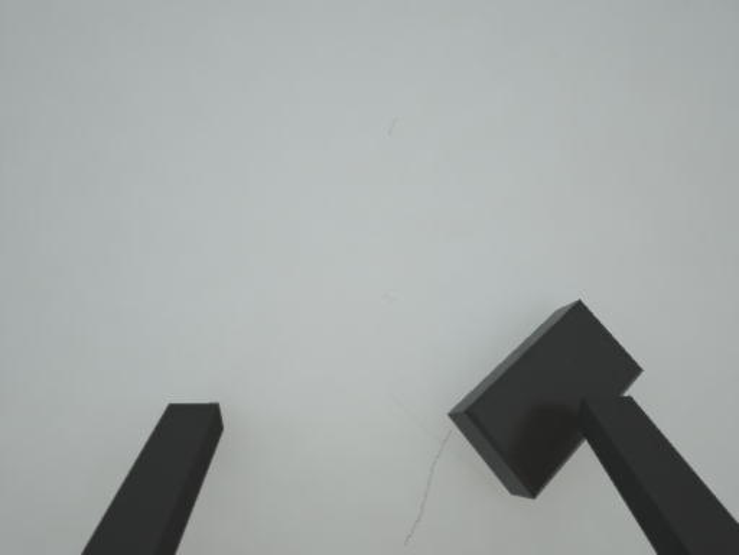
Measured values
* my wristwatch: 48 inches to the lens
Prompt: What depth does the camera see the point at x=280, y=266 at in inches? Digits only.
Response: 5.7

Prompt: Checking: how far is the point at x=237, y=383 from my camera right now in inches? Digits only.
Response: 5.1

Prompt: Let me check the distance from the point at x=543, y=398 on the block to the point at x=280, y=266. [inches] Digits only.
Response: 3.6

